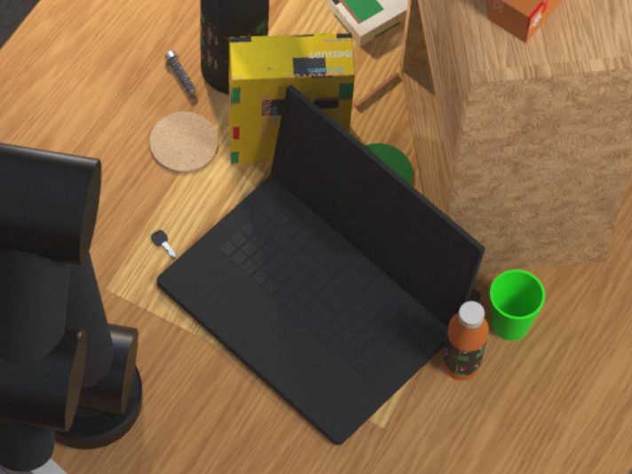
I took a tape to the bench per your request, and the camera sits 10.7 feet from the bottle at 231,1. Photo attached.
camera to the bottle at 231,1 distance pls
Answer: 10.7 feet
